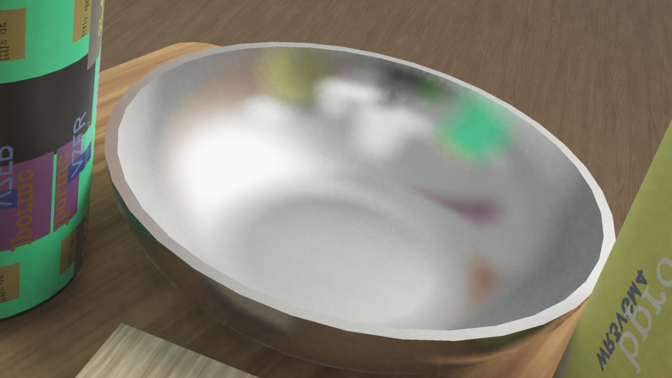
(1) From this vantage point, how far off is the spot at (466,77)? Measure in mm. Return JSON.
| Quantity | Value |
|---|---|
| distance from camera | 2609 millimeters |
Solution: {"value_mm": 2609}
